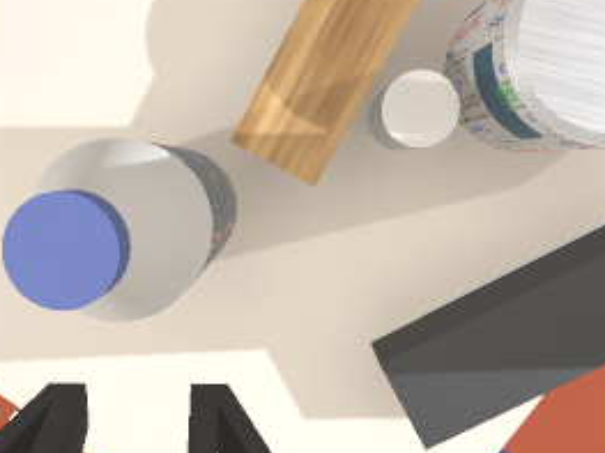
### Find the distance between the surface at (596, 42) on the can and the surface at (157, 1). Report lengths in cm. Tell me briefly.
About 20.2 cm.

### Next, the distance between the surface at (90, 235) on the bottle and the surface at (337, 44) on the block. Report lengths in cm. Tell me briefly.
Looks like 17.9 cm.

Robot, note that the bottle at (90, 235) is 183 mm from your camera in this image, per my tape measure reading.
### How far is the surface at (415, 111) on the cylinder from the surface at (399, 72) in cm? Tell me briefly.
I get 6.5 cm.

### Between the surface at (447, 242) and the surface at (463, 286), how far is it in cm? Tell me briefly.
I get 2.3 cm.

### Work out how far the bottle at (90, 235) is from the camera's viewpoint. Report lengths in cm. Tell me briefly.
I'll go with the given 18.3 cm.

